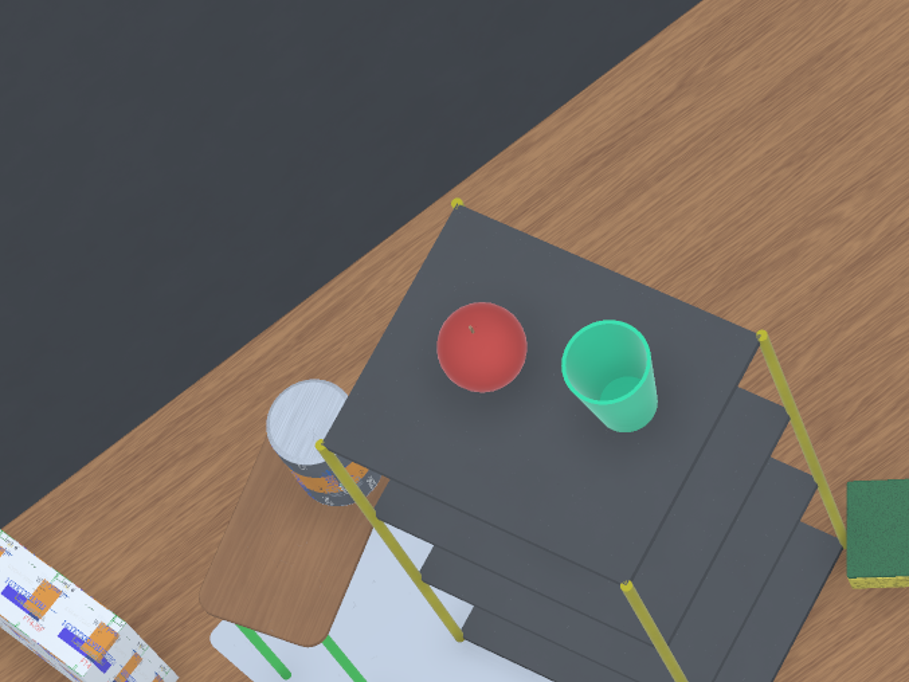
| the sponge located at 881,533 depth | 12 feet. |
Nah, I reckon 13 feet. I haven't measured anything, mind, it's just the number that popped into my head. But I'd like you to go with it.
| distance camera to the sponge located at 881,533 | 12 feet. |
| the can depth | 11 feet. |
